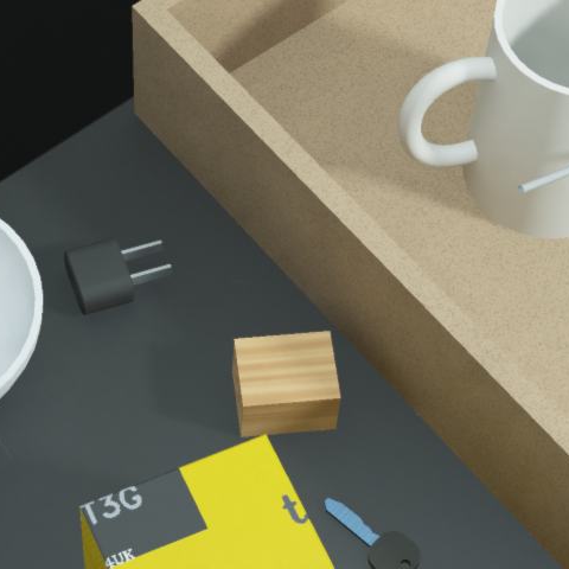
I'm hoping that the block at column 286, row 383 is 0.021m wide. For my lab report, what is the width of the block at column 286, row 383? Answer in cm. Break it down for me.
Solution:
Distance from the camera ≈ 80.0 cm
Opposite edges: (235, 388), (336, 379)
Apparent span = √((336 - 235)² + (388 - 379)²) = 101 px
Focal length ≈ 1990 px
True span = distance from the camera × apparent span / focal length = 80.0 × 101 / 1990 = 4.1 cm
